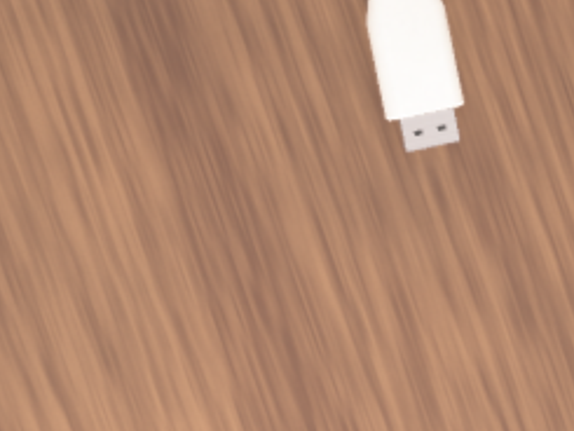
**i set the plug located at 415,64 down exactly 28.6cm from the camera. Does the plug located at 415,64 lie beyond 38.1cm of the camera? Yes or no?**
No

